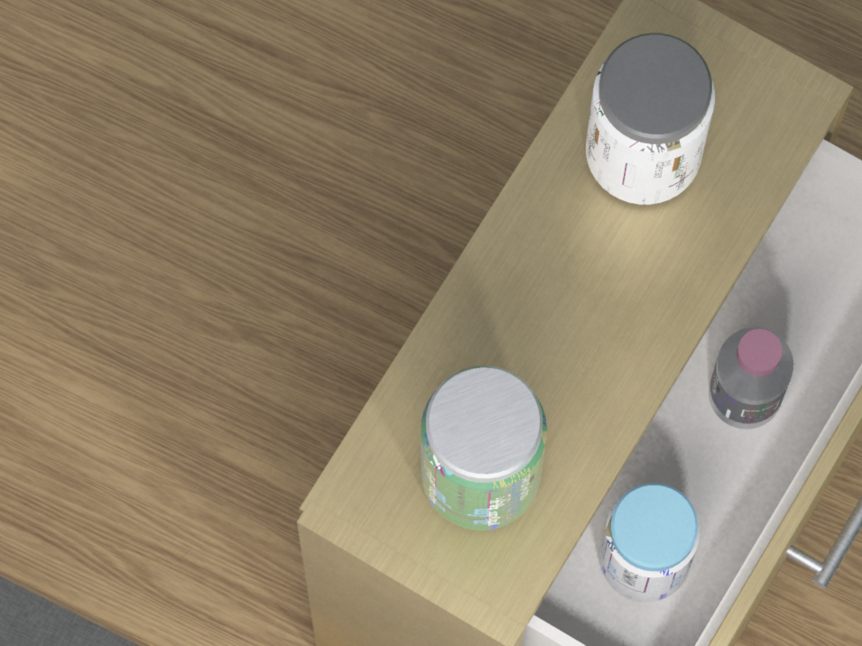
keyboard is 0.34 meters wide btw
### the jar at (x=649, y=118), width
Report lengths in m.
0.08 meters

